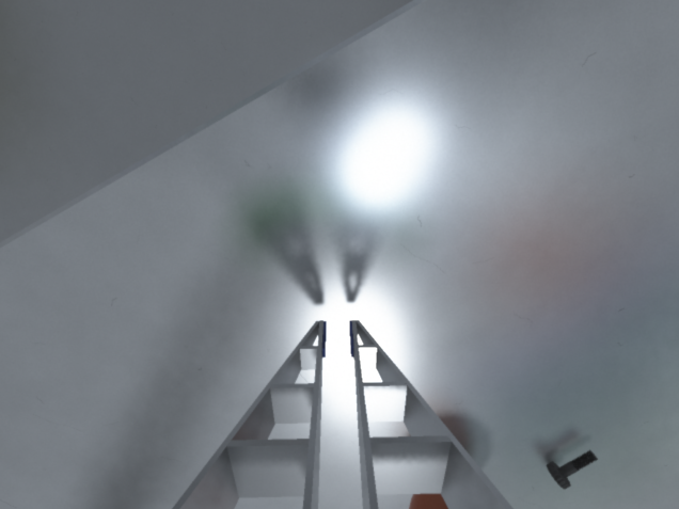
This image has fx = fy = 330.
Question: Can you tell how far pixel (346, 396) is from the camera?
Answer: 18.4 centimeters.

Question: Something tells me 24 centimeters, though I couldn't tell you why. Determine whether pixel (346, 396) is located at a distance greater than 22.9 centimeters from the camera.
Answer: No.

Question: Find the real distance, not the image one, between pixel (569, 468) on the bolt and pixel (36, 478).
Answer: 32.4 centimeters.

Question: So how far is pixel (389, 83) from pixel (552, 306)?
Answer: 13 centimeters.

